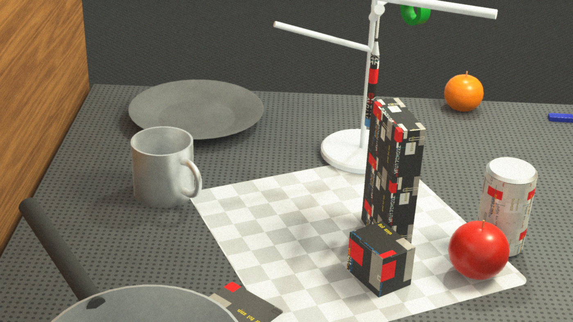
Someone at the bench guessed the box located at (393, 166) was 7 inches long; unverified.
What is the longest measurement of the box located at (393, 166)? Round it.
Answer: about 6 inches
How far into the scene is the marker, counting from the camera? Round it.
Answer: about 45 inches
